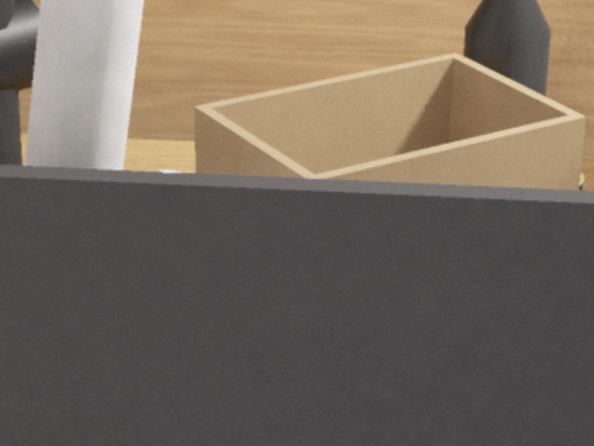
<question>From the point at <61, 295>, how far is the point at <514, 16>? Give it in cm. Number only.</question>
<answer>74.4</answer>
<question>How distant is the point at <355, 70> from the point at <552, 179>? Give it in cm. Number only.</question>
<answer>61.5</answer>
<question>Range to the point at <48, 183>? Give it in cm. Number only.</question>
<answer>119.2</answer>
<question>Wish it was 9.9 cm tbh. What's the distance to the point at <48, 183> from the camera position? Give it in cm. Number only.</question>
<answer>119.2</answer>
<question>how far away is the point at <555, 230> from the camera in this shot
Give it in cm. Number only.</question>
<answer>118</answer>
